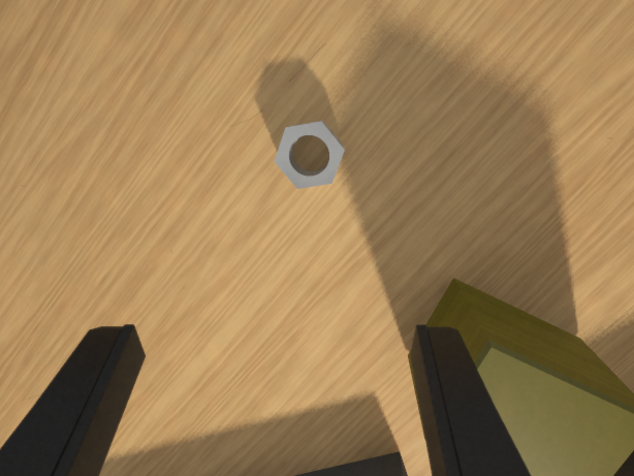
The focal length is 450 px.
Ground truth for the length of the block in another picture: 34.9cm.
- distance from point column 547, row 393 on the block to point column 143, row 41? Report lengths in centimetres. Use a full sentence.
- The segment joining point column 547, row 393 on the block and point column 143, row 41 has a length of 20.8cm.
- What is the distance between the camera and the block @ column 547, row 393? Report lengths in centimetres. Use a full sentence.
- In camera coordinates, the block @ column 547, row 393 has a depth of 15.4cm.
